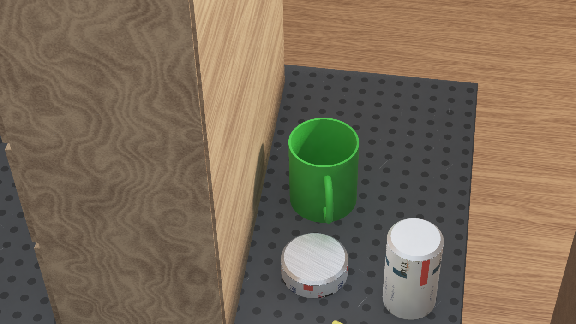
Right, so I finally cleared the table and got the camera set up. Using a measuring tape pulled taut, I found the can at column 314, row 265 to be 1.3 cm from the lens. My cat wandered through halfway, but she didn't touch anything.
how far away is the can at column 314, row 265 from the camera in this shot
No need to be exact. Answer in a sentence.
That 1.3 cm doesn't fit this picture. I'd estimate 1.3 meters.

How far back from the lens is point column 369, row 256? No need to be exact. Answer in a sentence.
I'd estimate 1.4 meters.

